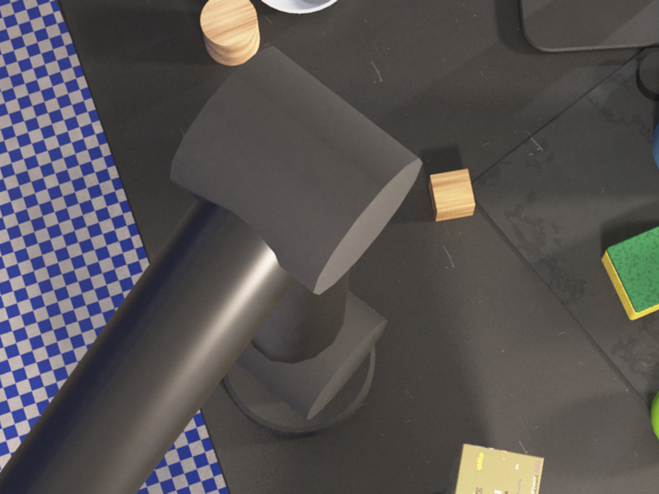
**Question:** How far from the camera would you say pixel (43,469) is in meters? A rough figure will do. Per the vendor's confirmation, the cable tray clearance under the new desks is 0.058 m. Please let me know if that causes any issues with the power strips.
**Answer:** 1.08

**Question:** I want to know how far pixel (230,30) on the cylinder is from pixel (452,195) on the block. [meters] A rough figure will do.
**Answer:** 0.24

